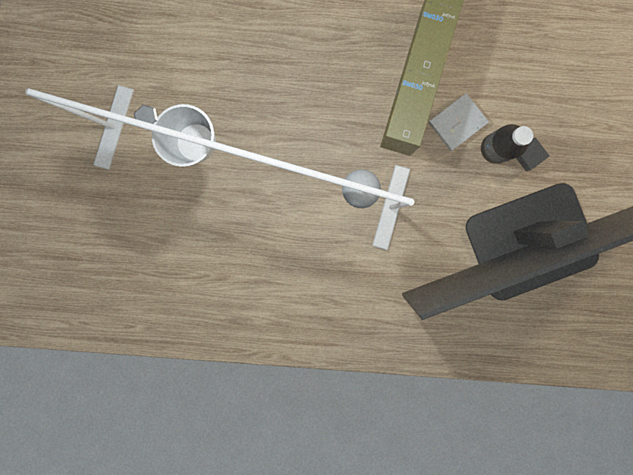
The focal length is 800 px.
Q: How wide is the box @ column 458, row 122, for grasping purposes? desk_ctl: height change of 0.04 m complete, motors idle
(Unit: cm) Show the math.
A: Depth ≈ 150.2 cm
Edges: (439, 137), (477, 107)
Span in pixels = √((477 - 439)² + (137 - 107)²) = 48 px
Real span = depth · span in pixels / focal length = 150.2 · 48 / 800 = 9.0 cm
